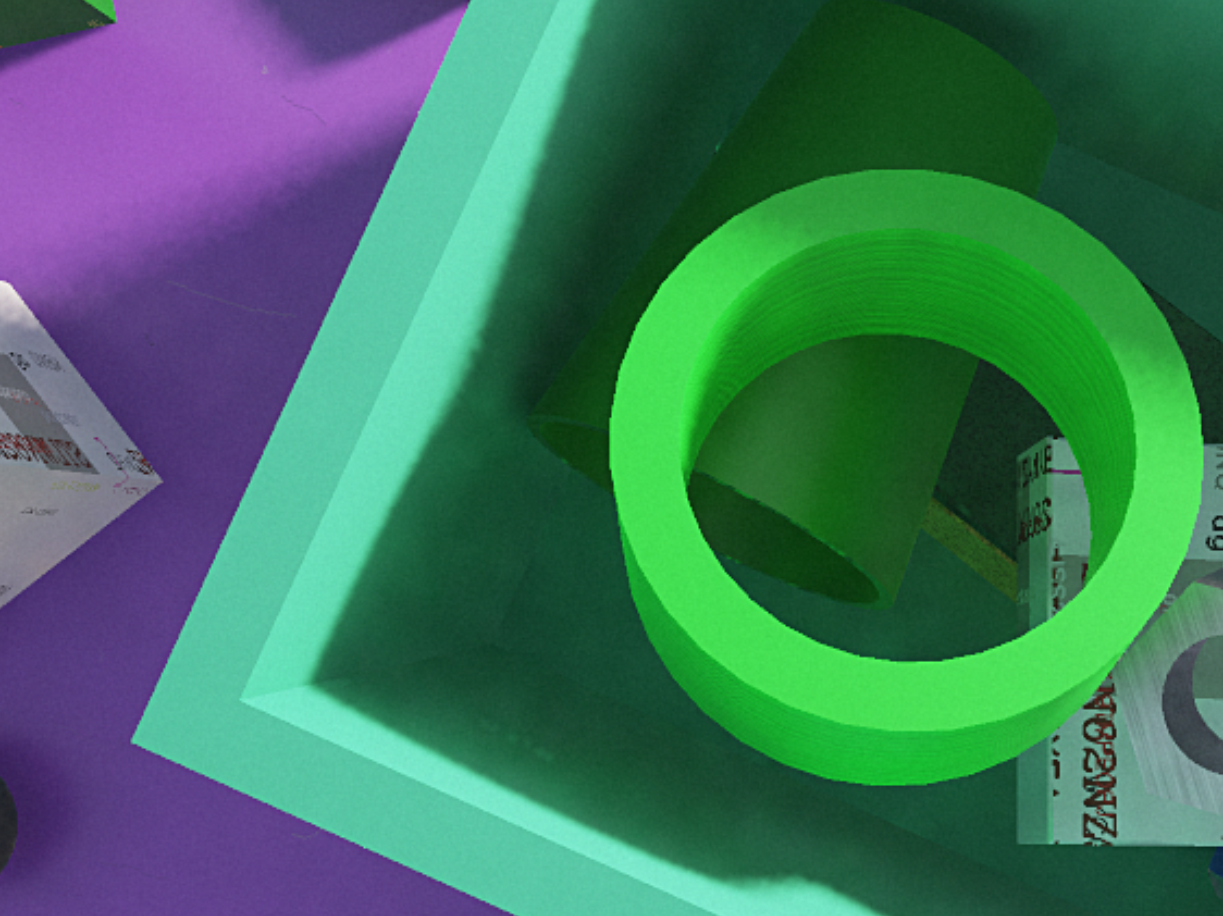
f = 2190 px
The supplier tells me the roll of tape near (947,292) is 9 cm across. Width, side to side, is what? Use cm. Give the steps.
True span = 9.0 cm (from the question)
No estimate is needed, so the answer is 9.0 cm.
